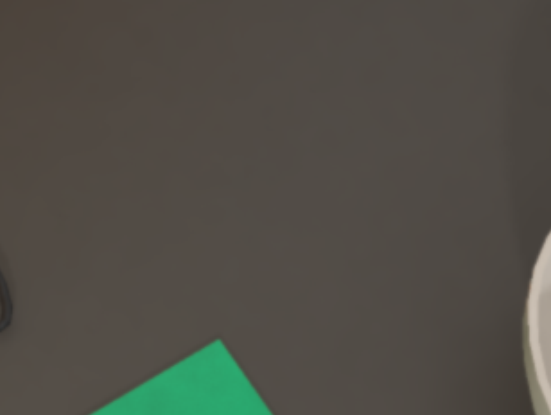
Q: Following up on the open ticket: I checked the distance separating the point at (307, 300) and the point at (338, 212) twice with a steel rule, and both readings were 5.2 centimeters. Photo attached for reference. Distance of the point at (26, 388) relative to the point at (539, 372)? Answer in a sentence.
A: It comes to 22 centimeters.
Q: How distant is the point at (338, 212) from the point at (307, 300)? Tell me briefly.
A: 5.2 centimeters
